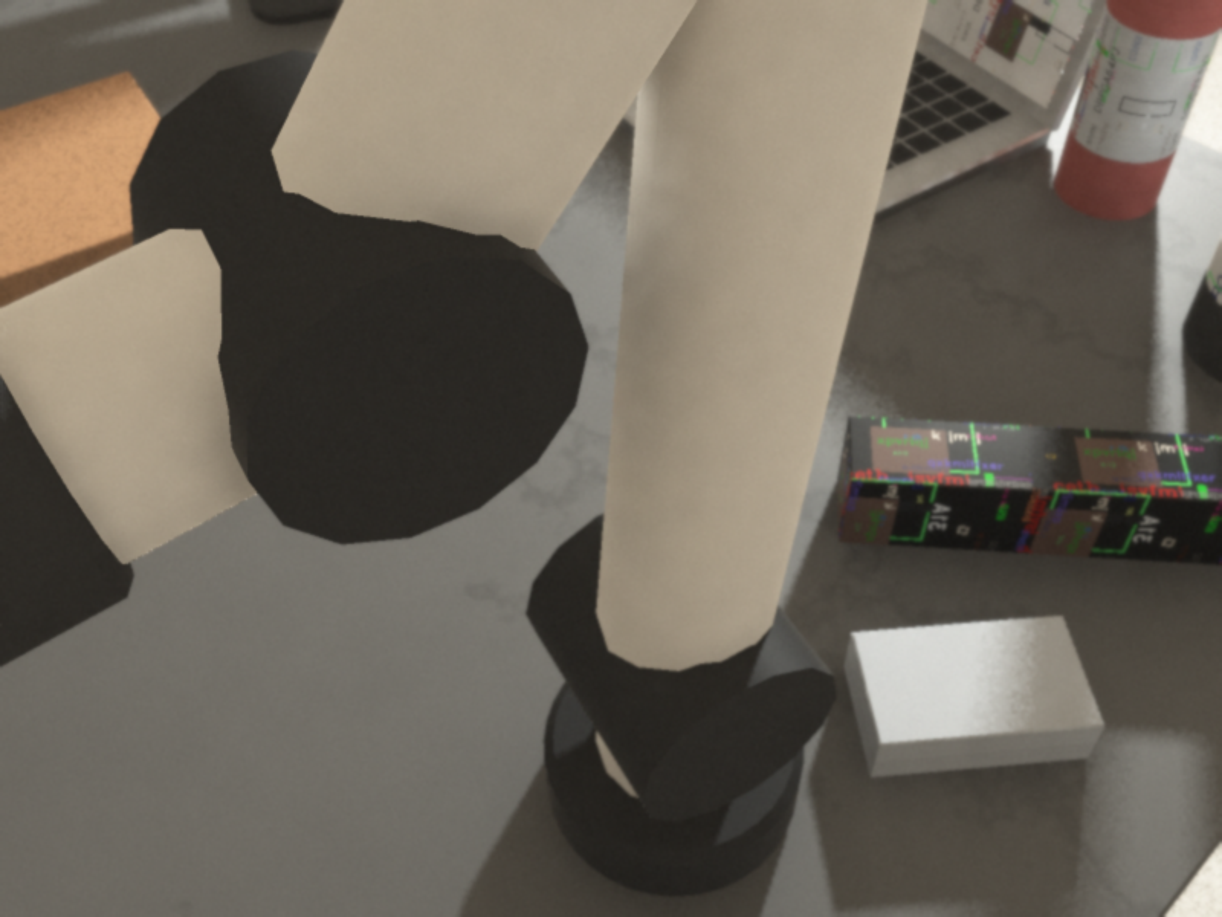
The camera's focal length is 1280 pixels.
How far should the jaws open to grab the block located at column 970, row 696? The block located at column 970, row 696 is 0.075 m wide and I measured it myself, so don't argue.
0.075 m
